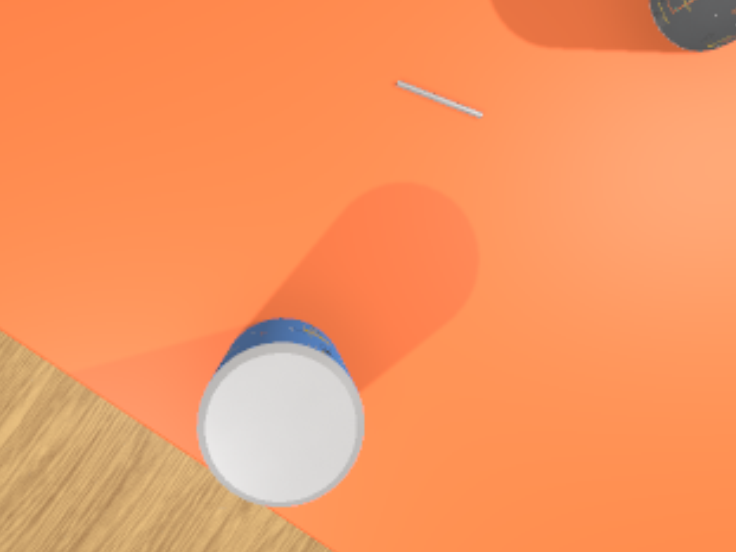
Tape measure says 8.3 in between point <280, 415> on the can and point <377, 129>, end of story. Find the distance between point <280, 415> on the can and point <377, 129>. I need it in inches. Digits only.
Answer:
8.3
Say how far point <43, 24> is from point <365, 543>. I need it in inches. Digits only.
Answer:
15.8
